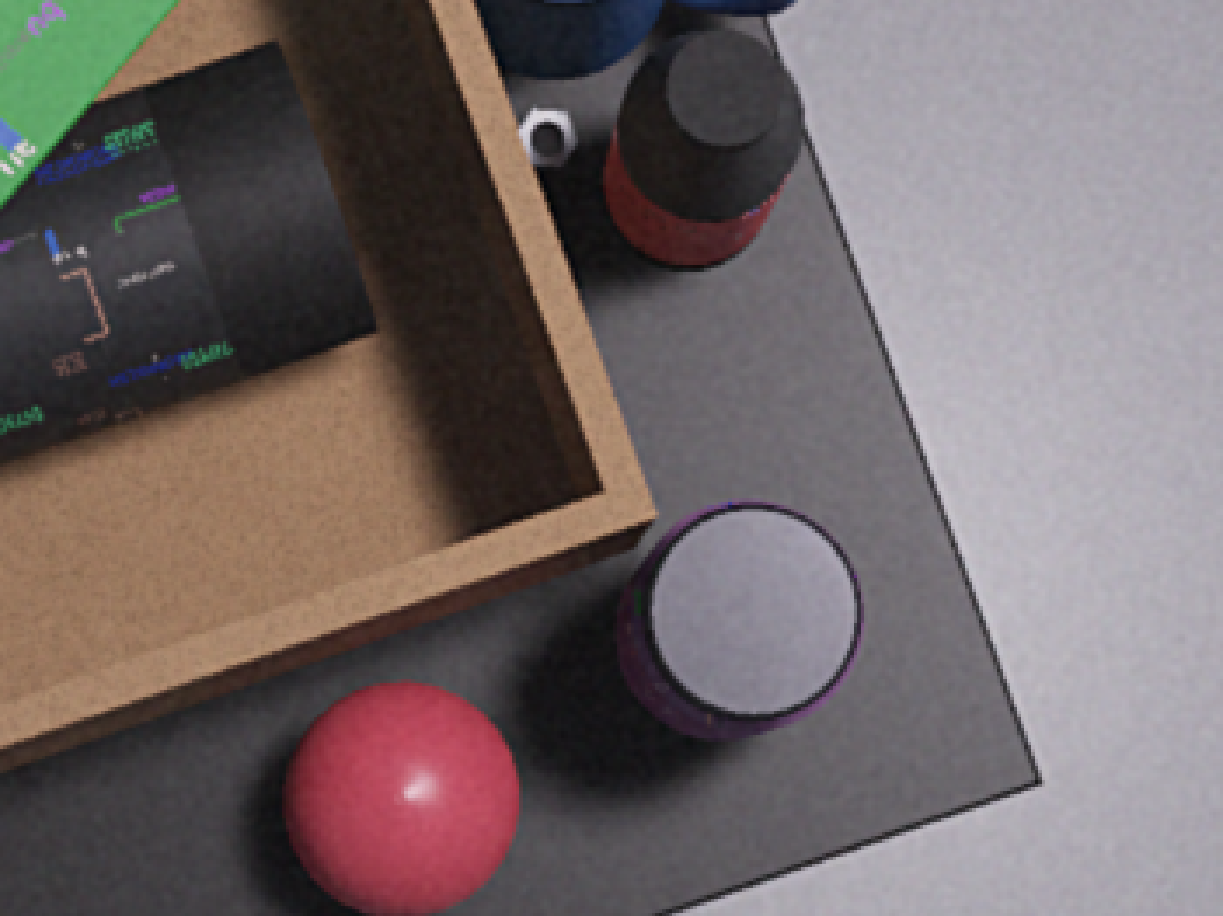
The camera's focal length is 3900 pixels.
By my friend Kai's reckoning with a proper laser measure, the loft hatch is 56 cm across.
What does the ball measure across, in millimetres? 65 mm
